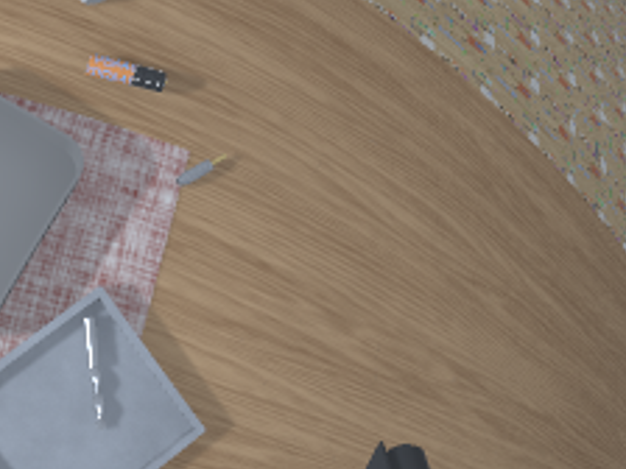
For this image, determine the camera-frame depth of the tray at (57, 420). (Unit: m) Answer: 0.322
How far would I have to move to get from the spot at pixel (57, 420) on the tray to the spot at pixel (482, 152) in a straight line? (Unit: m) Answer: 0.558
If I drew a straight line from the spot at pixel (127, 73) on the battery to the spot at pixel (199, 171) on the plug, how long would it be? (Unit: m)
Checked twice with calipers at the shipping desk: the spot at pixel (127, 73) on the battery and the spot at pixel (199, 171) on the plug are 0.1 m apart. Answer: 0.1
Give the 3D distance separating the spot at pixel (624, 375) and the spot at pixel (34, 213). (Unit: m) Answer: 0.919
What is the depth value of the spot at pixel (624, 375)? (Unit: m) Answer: 0.786
